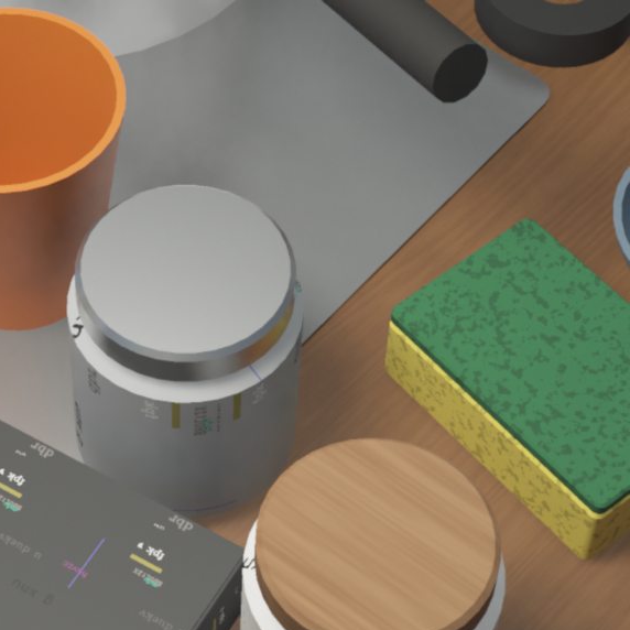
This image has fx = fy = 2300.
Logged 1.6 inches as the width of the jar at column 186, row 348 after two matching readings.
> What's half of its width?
0.8 inches
